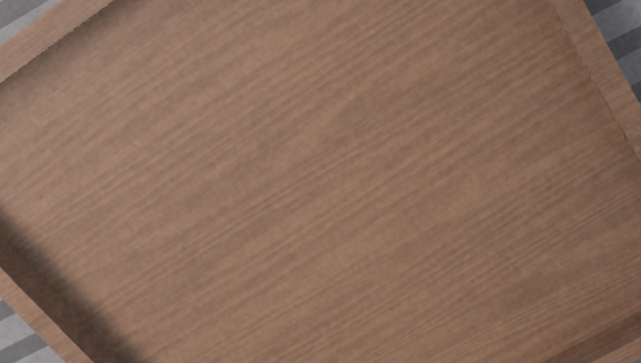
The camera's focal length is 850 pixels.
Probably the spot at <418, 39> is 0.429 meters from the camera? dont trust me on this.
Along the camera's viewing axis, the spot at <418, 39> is 0.221 meters out.
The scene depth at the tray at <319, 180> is 0.239 meters.
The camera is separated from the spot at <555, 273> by 0.245 meters.
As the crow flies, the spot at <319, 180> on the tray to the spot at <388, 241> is 0.027 meters.
